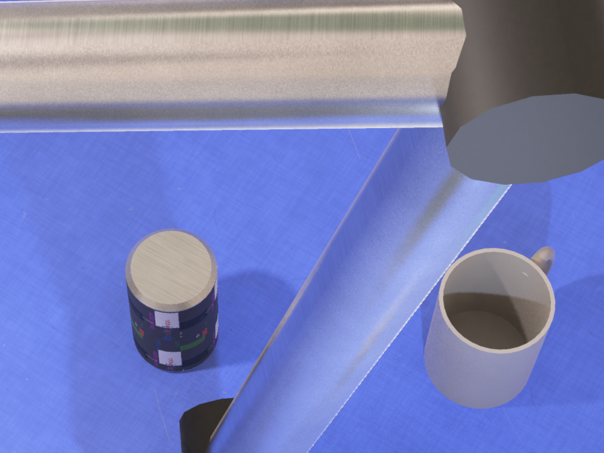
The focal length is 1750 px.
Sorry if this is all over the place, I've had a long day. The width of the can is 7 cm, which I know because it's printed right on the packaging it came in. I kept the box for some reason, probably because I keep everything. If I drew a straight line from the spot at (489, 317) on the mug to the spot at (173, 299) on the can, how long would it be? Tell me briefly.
It comes to 30 cm.

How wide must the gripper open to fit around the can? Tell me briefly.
7 cm wide.

